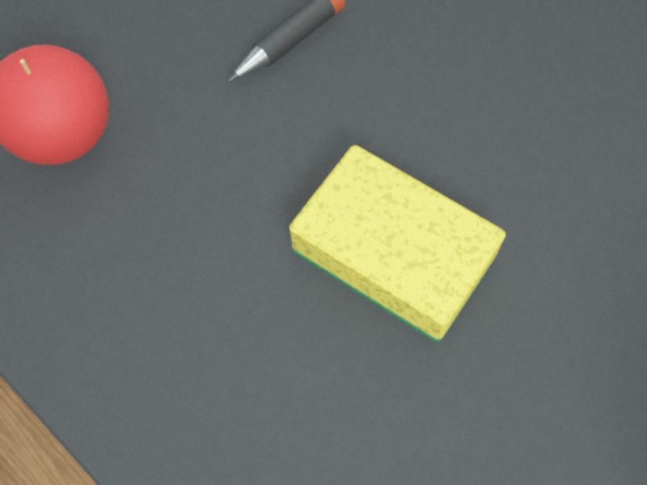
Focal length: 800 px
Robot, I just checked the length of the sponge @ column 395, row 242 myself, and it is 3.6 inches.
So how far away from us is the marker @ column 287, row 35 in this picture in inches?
18.2 inches
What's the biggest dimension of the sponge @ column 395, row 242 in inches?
3.6 inches
